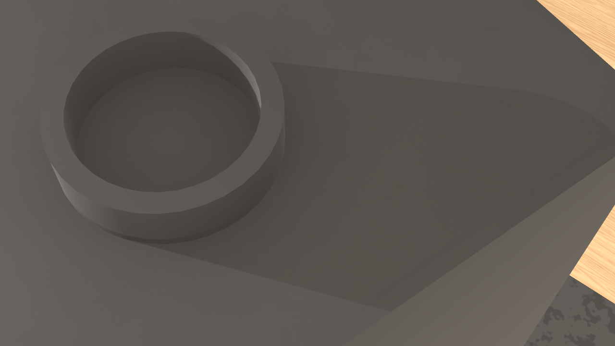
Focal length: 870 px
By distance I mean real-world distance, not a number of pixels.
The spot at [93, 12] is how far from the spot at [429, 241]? around 7.2 in
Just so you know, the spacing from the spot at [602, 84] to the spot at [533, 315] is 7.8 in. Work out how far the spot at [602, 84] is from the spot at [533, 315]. 7.8 in
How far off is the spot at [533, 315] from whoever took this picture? around 20.8 in
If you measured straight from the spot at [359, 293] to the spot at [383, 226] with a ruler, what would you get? around 1.2 in
